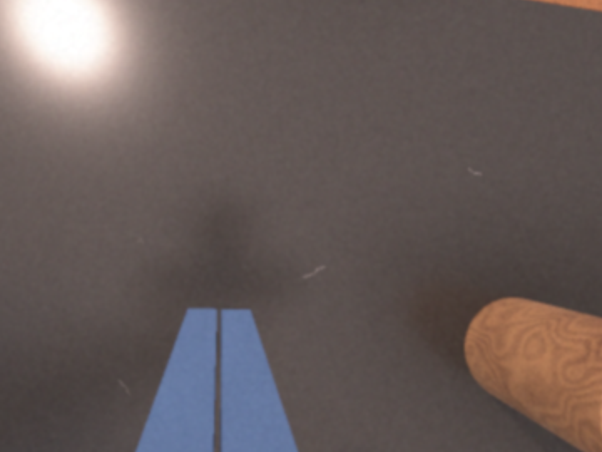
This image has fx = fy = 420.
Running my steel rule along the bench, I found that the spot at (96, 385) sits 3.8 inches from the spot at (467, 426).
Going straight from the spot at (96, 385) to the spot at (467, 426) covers 3.8 inches.
